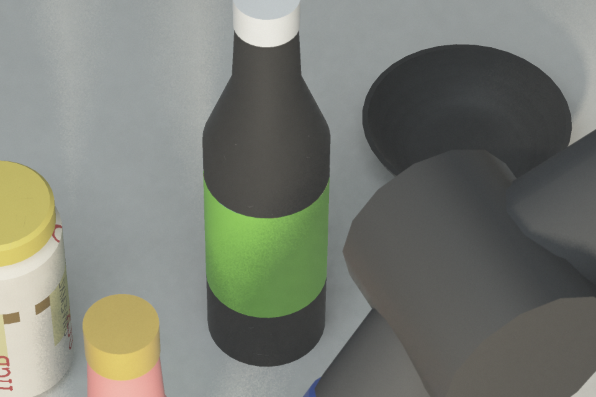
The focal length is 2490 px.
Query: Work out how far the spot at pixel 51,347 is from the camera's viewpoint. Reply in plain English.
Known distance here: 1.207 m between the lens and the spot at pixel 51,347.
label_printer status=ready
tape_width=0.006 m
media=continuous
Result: 1.207 m.
